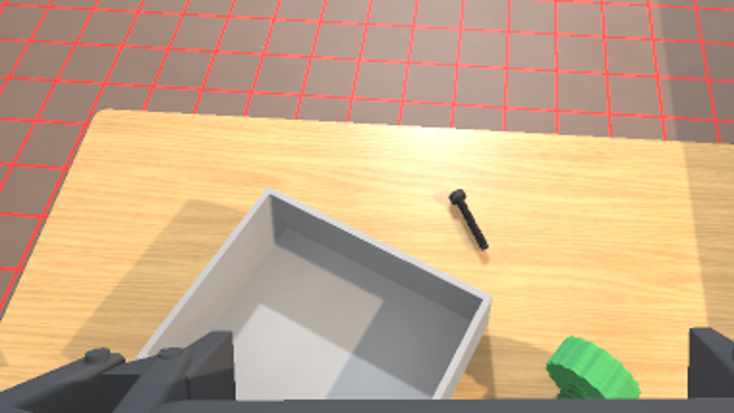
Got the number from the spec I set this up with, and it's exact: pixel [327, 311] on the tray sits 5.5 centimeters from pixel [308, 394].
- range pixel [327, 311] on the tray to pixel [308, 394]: 5.5 centimeters
